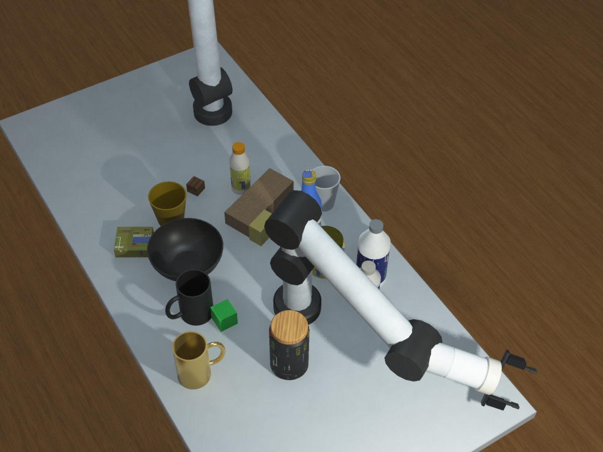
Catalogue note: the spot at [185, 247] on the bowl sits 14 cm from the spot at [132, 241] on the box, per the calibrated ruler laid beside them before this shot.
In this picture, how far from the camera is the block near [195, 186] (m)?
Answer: 2.58 meters
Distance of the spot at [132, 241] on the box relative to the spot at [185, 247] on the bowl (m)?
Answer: 0.14 meters
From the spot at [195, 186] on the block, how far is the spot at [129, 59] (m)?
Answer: 1.85 meters
